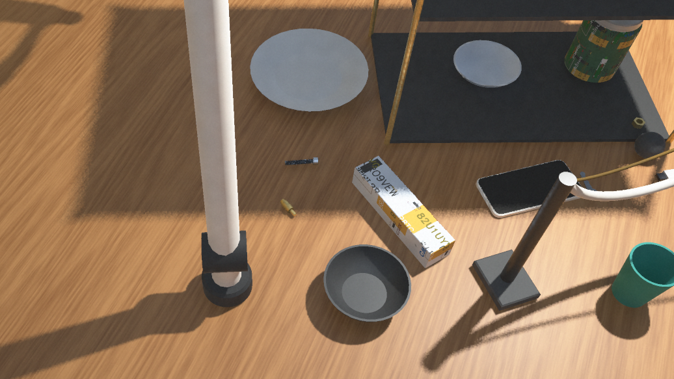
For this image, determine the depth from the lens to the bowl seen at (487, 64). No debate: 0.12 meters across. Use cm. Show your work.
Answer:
Real size ≈ 12.0 cm (from the question)
Edge pixels: (454, 64), (520, 64)
Apparent size = 520 − 454 = 66 px
Focal length ≈ 670 px
Distance = focal length × real size ÷ apparent size = 670 × 12.0 ÷ 66 = 121.8 cm
